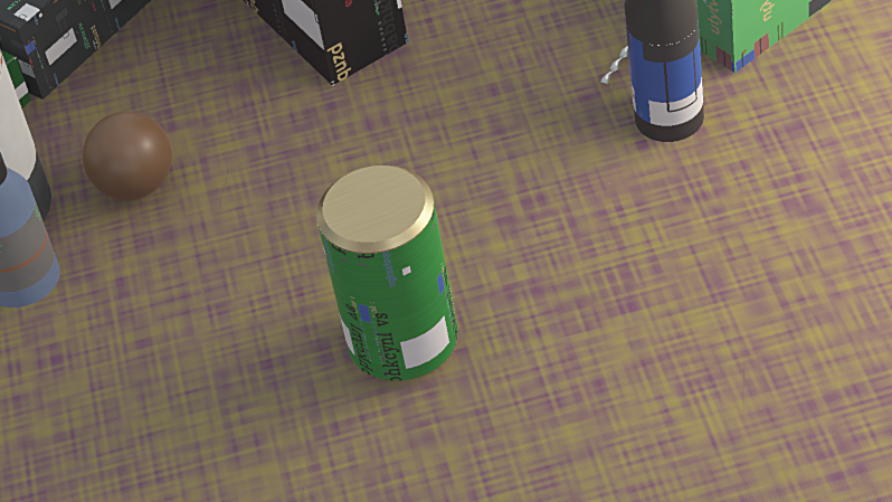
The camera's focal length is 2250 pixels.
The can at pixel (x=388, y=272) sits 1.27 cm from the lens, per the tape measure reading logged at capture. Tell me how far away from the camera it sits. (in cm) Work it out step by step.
1.27 cm can't be right, so I'll go by the picture.
Actual size ~ 6.4 cm
Edges: (332, 285), (444, 262)
Size in pixels = sqrt((444 - 332)**2 + (285 - 262)**2) = 114 px
Distance from the camera = focal length * actual size / size in pixels = 2250 * 6.4 / 114 = 126.3 cm
